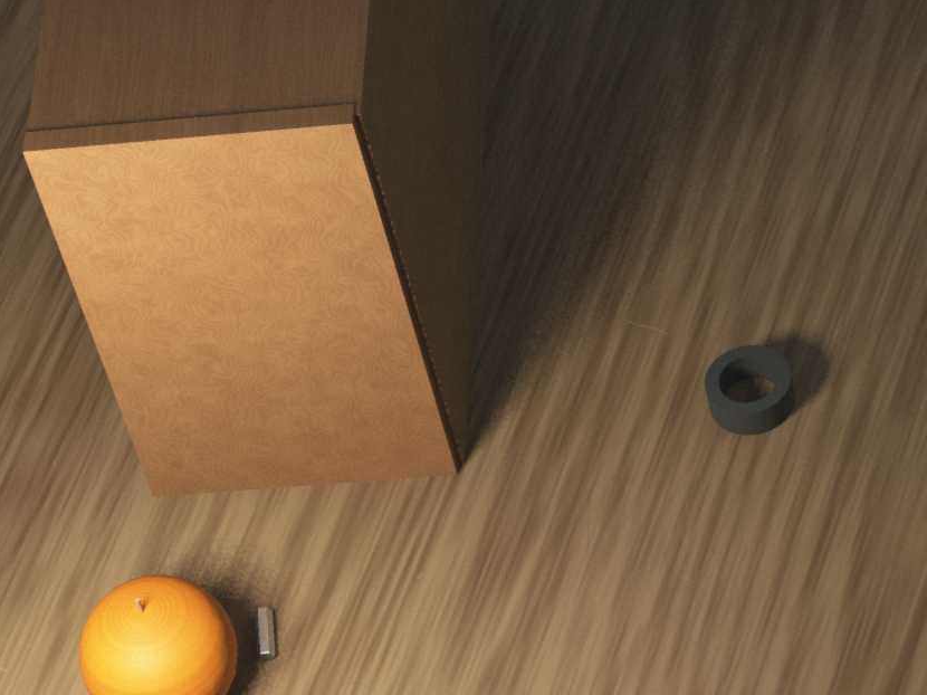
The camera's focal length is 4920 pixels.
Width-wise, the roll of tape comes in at 0.05 m.
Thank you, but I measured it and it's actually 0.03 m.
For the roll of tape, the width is 0.03 m.
